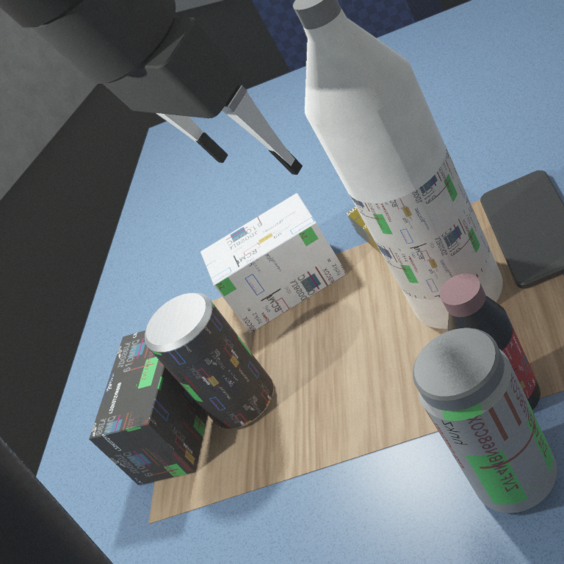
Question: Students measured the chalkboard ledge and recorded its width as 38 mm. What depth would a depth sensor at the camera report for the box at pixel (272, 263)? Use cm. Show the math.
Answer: Actual size ≈ 11.6 cm
Opposite edges: (221, 294), (322, 232)
Size in pixels = √((322 − 221)² + (294 − 232)²) = 119 px
Focal length ≈ 860 px
Depth = focal length × actual size ÷ size in pixels = 860 × 11.6 ÷ 119 = 83.8 cm
